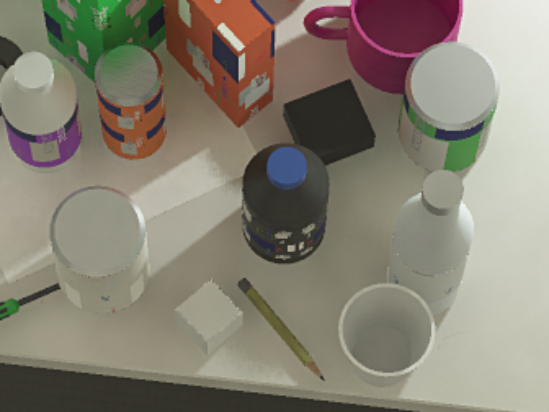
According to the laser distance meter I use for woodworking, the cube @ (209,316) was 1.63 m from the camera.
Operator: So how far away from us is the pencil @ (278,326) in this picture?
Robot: 1.65 m.
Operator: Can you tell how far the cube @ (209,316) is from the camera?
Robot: 1.63 m.
